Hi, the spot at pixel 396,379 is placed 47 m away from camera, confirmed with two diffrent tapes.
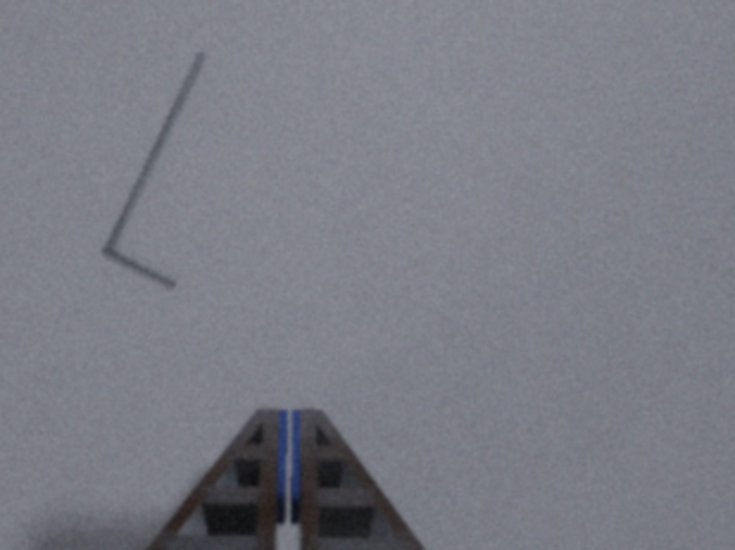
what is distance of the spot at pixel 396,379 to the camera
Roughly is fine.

Roughly 0.21 m. The 47 m figure must have the wrong number or unit.

